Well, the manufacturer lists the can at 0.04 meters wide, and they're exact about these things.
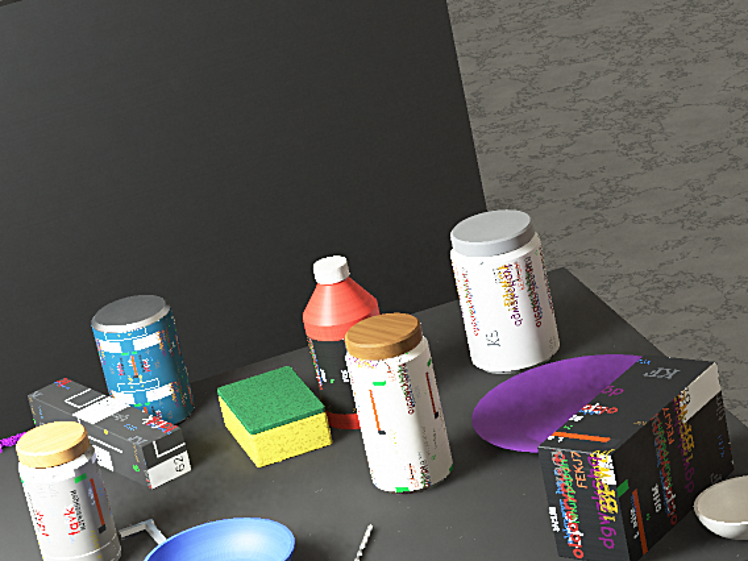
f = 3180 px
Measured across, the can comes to 0.04 meters.
